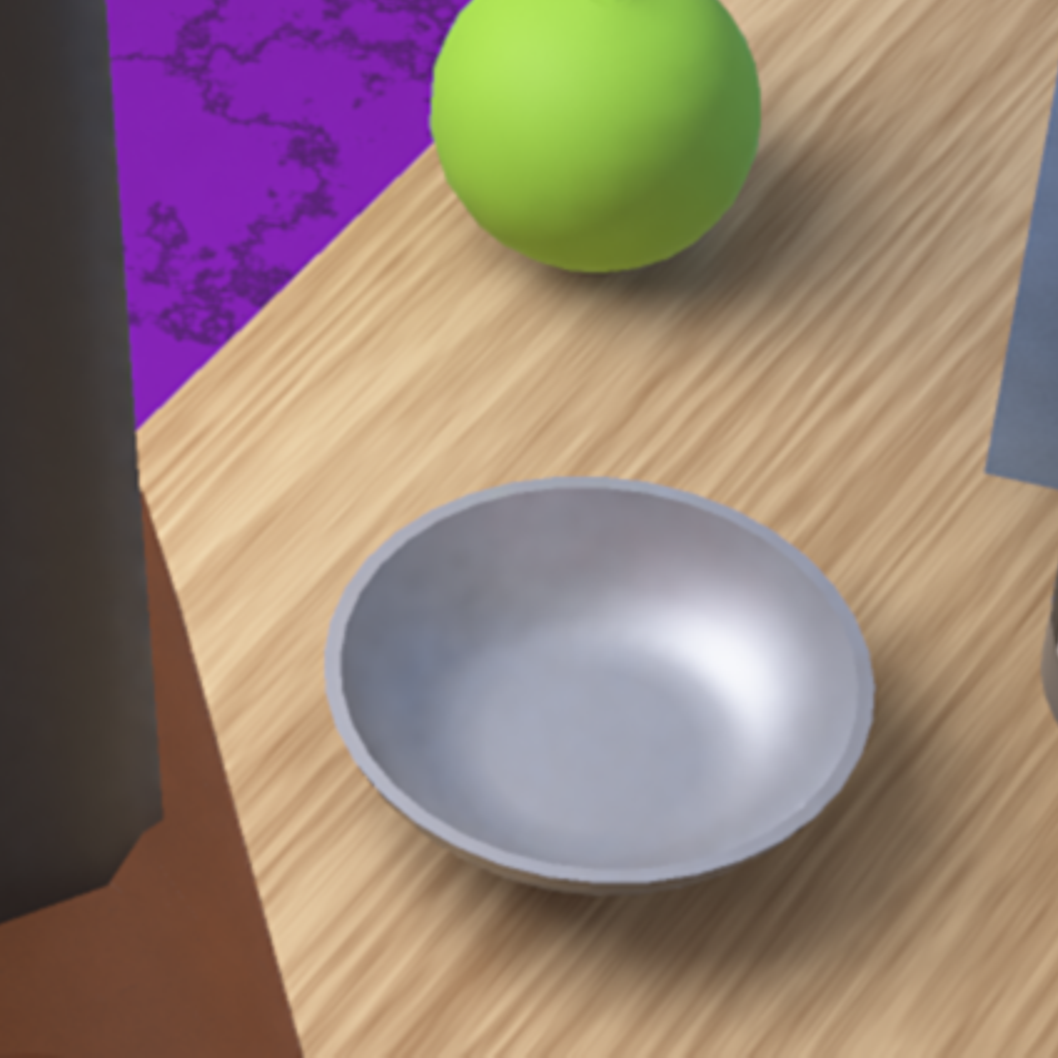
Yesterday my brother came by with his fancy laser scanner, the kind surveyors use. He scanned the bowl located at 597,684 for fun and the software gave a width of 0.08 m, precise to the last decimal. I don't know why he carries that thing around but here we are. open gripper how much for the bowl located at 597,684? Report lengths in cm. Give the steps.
Real span ≈ 8.0 cm (from the question)
So the width is 8.0 cm.
